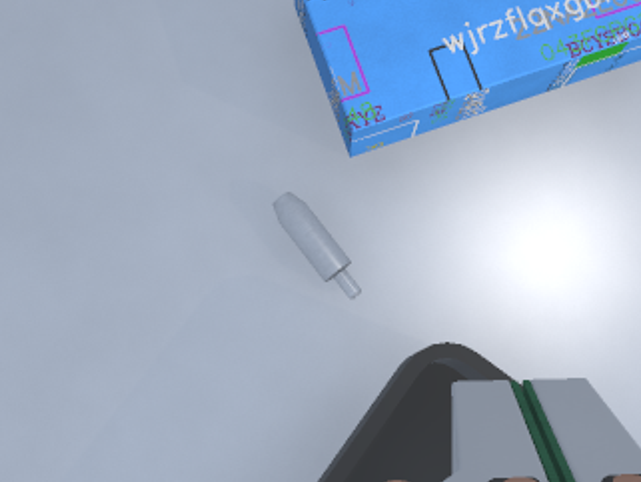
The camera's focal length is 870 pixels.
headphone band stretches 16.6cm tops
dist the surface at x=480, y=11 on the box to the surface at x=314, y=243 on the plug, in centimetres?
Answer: 10.3
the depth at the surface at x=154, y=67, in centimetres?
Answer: 34.2
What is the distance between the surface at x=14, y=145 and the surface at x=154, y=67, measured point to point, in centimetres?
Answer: 6
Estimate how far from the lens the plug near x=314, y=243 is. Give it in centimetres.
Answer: 31.7
